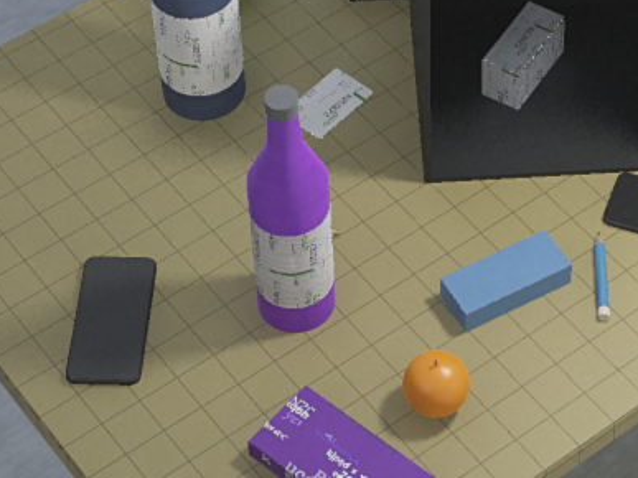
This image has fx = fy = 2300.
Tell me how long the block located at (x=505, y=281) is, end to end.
12 cm.
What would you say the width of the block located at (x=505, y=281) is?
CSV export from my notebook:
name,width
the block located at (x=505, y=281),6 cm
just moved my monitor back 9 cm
6 cm.
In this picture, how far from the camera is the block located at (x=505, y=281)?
238 cm.
